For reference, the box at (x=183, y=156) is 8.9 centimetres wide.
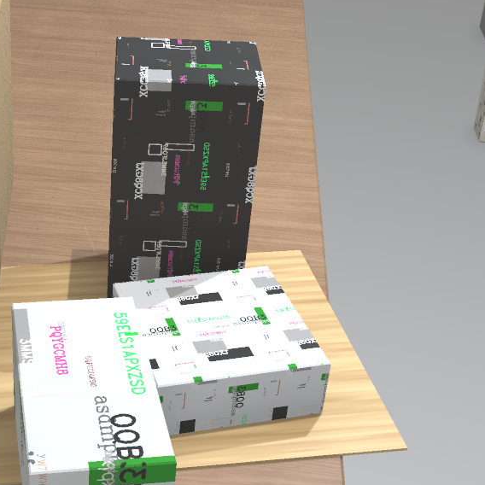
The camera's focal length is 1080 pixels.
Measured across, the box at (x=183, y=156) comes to 8.9 centimetres.
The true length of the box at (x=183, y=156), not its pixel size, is 15.1 centimetres.
